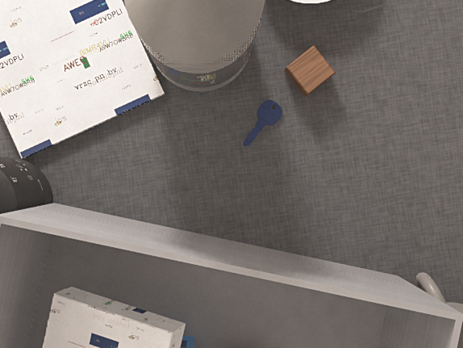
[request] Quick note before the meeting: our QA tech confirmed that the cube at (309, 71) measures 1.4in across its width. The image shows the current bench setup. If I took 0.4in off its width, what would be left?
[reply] 1in
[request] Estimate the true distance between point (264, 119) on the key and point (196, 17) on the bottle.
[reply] About 12.1in
